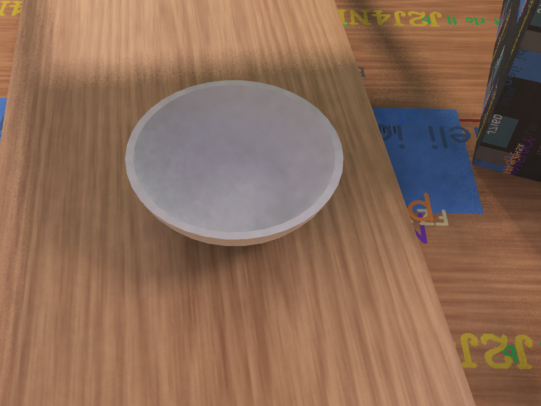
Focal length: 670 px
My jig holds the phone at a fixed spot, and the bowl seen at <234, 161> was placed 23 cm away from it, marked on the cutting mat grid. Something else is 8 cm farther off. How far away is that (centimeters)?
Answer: 31 cm
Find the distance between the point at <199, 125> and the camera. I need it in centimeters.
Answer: approximately 23.2 cm
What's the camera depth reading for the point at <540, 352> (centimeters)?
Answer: approximately 20.5 cm
